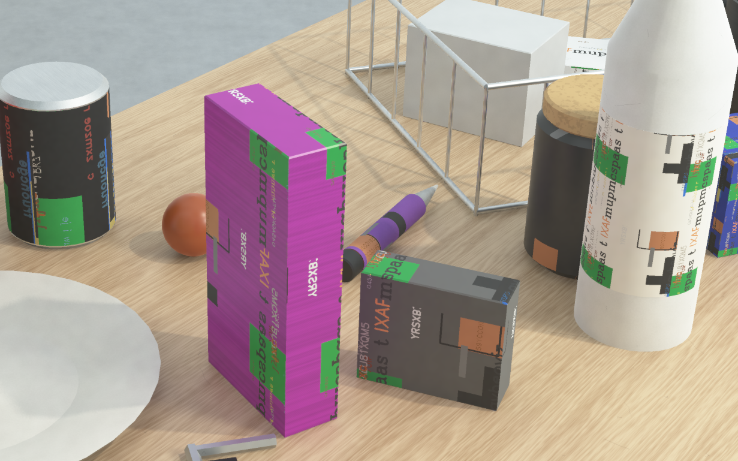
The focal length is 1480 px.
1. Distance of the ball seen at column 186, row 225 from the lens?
About 0.976 metres
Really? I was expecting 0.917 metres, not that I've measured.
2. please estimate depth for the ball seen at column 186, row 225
About 0.976 metres
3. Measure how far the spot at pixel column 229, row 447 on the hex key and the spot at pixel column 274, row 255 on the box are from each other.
About 0.114 metres
